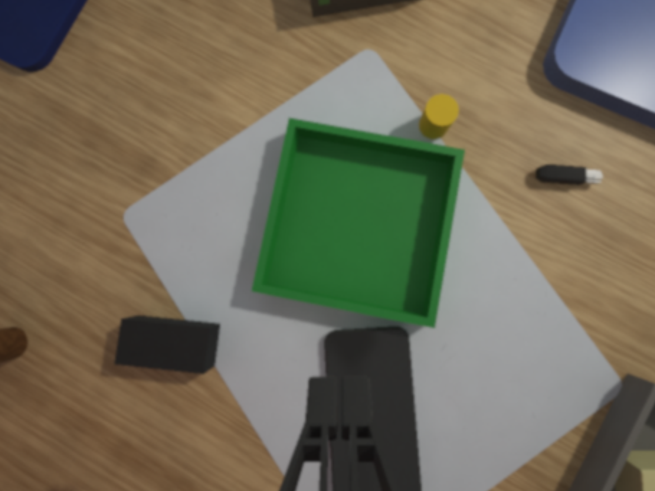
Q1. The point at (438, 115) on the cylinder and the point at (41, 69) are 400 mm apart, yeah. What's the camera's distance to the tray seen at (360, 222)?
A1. around 354 mm

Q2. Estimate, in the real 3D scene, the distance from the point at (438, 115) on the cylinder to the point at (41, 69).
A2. 400 mm

